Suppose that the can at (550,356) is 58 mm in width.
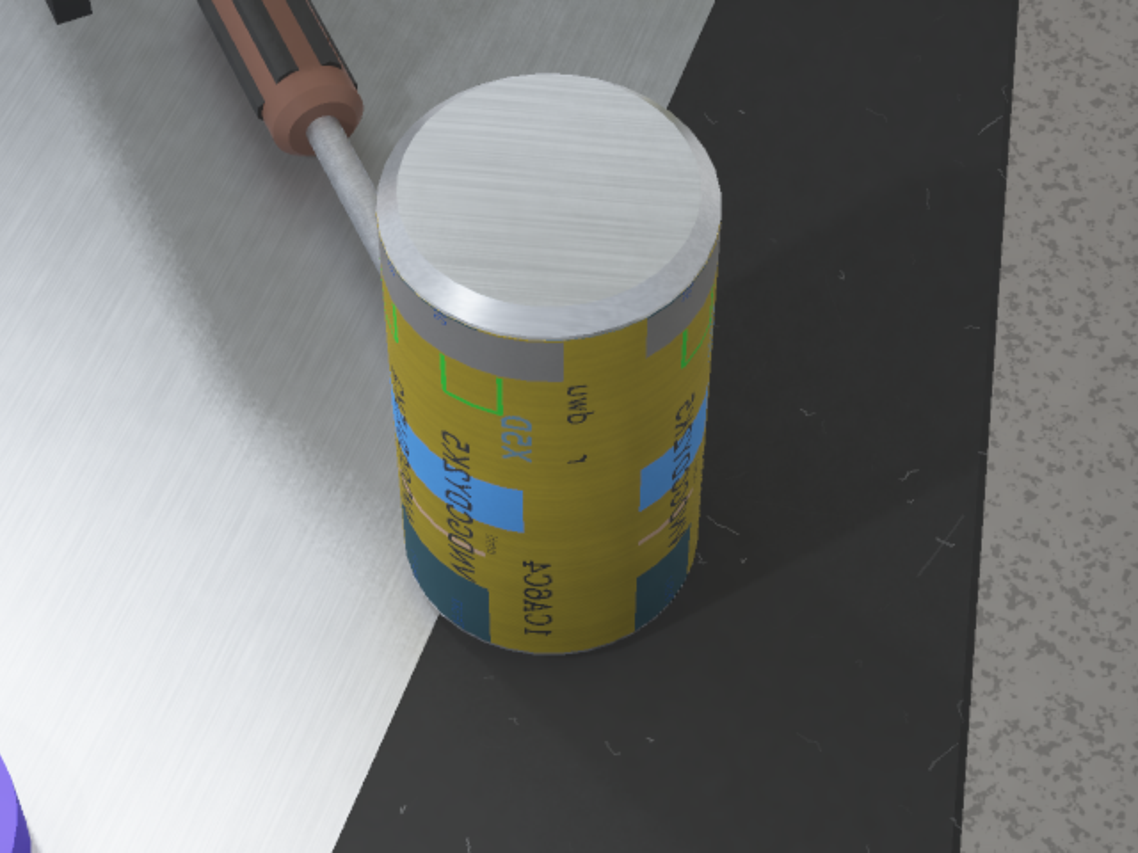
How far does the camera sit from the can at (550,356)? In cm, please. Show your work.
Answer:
Actual size ~ 5.8 cm (as stated)
Edge pixels: (390, 365), (710, 365)
Apparent size = 710 - 390 = 320 px
Focal length ~ 2720 px
Distance from the camera = focal length * actual size / apparent size = 2720 * 5.8 / 320 = 49.3 cm
